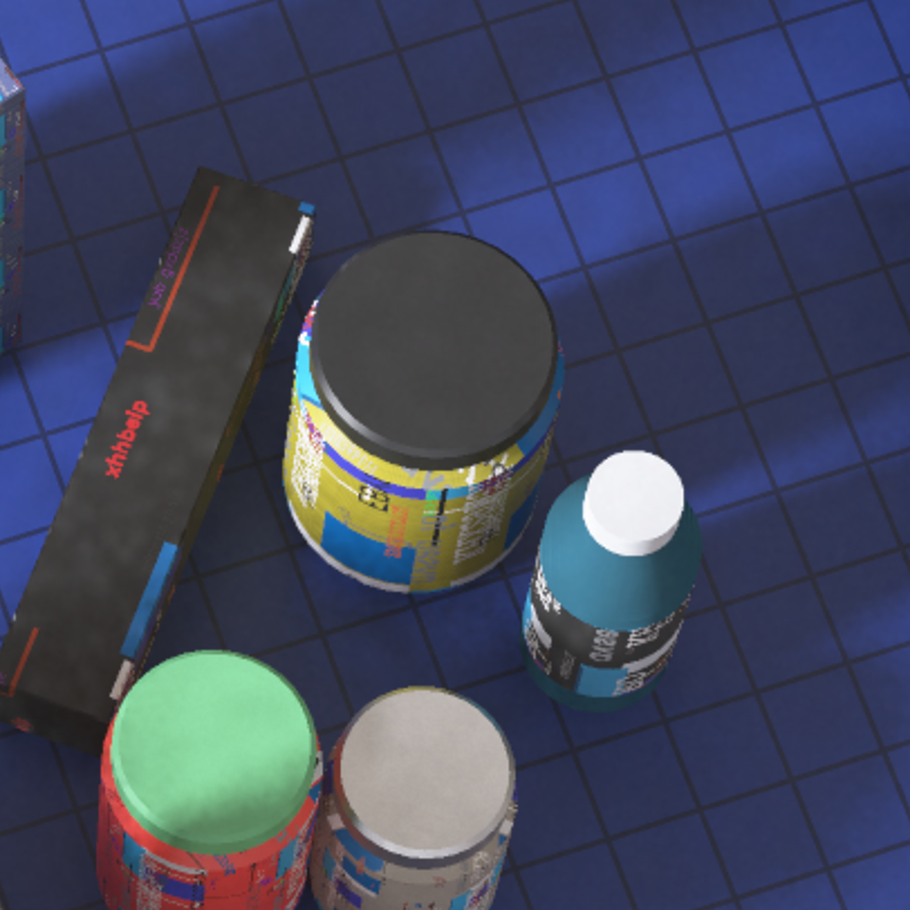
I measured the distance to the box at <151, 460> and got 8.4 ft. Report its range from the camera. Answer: 8.4 ft
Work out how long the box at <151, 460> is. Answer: About 0.9 ft
